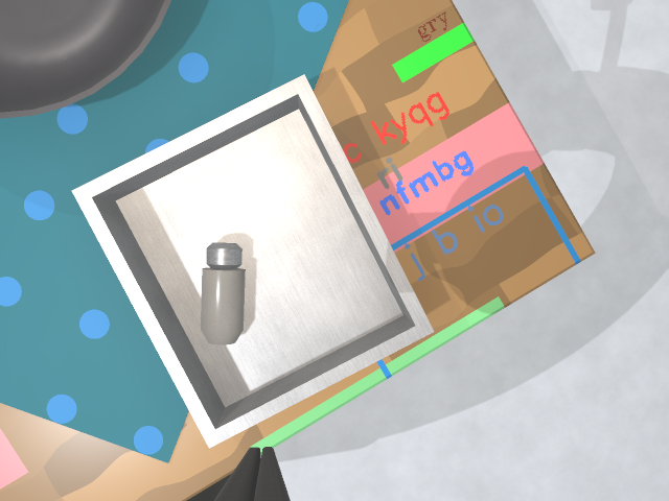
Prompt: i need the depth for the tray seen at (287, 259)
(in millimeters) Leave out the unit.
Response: 332

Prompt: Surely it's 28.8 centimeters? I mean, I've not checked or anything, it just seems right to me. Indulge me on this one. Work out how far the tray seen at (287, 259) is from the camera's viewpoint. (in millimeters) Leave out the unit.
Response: 332

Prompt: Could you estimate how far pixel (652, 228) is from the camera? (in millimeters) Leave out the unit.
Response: 1041

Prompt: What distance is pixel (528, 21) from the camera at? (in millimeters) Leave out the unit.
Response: 1017

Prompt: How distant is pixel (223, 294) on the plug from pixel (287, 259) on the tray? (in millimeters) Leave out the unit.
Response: 44

